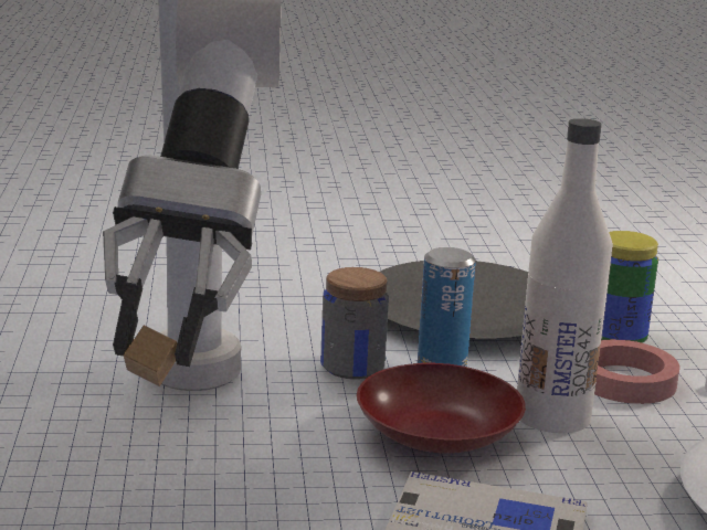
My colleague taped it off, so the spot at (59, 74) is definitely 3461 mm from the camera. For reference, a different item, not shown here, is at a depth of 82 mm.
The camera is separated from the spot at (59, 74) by 3461 mm.
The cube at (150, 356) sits 1124 mm from the camera.
